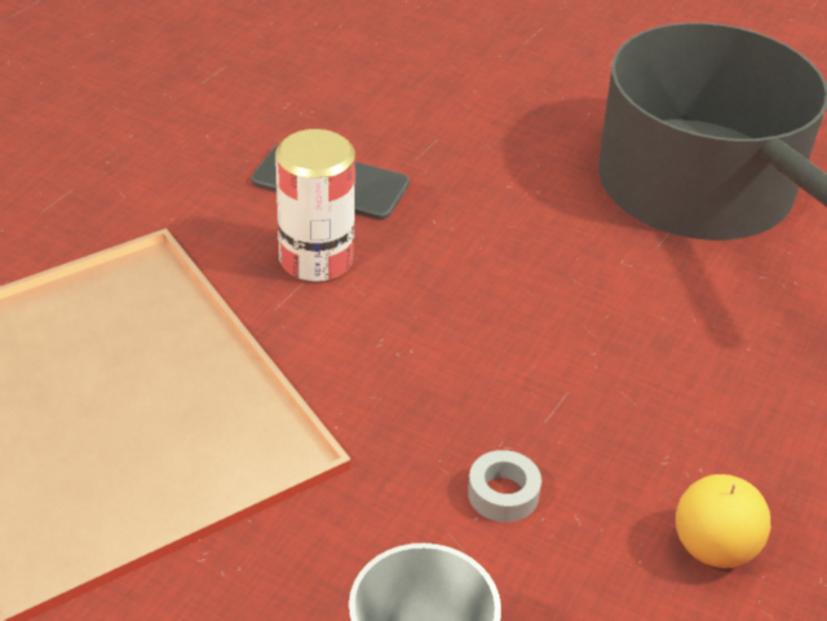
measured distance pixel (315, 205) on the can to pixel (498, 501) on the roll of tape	30.1 centimeters.
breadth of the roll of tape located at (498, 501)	5.3 centimeters.
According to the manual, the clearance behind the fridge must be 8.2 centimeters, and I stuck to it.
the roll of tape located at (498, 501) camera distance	96.1 centimeters.
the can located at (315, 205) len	13.3 centimeters.
